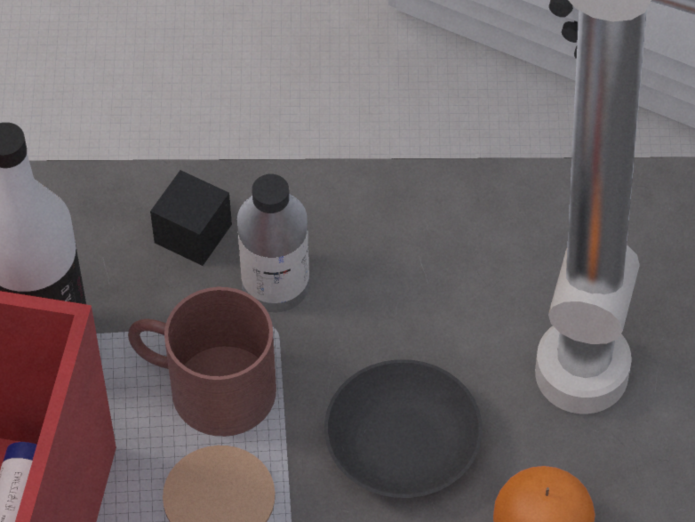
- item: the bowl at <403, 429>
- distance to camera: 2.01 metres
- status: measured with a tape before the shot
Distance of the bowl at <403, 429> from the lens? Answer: 2.01 metres
